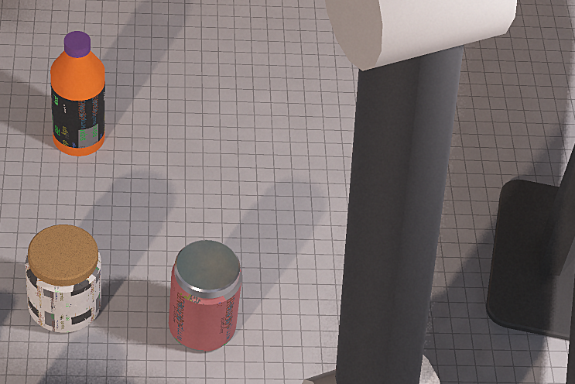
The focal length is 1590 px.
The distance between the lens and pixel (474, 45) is 7 ft.
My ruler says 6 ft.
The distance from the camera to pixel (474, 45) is 6 ft.
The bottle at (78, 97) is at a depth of 5 ft.
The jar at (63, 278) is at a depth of 5 ft.
